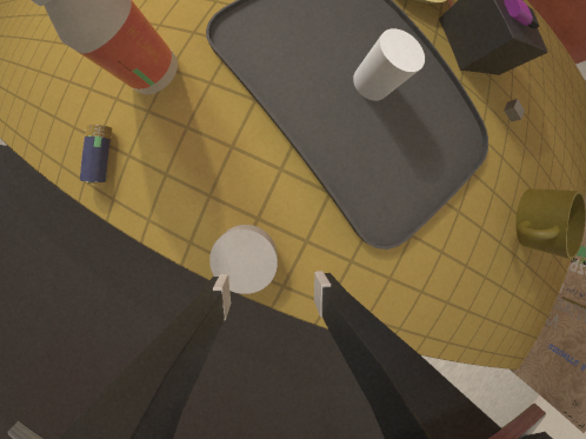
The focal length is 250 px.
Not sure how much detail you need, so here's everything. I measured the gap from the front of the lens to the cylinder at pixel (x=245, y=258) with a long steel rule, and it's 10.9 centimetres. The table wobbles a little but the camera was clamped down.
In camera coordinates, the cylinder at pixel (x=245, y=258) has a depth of 10.9 centimetres.
